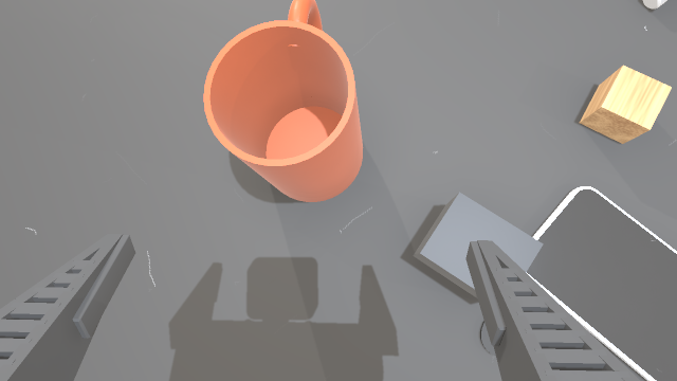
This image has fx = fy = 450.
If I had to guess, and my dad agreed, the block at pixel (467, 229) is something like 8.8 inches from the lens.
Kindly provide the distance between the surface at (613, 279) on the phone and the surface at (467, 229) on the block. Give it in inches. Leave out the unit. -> 4.1
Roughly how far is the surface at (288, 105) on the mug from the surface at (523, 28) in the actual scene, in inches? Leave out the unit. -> 6.7
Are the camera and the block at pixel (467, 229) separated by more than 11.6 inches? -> no
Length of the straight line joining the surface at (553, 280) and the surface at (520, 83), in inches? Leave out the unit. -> 5.1
